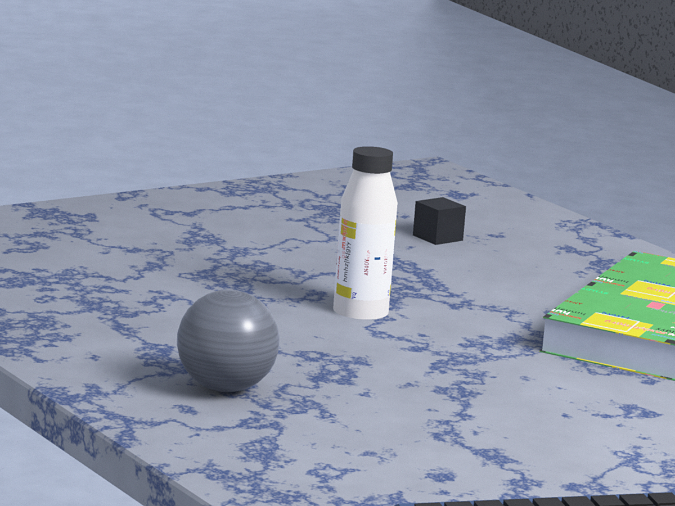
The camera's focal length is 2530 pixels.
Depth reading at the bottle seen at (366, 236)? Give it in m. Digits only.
1.89
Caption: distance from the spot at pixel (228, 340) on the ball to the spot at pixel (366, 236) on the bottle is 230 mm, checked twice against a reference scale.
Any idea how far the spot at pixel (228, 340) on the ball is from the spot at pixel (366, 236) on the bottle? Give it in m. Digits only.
0.23
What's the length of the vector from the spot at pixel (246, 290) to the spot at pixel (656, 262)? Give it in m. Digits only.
0.33
